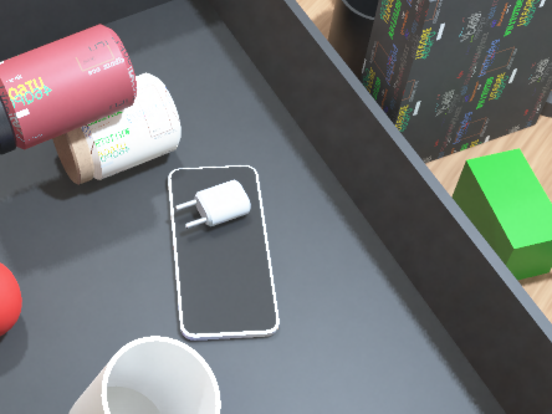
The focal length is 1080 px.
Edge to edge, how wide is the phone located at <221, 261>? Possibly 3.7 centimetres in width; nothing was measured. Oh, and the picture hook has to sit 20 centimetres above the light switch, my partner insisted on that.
7.7 centimetres.
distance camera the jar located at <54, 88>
82.8 centimetres.
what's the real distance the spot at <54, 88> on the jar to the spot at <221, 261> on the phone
19.8 centimetres.
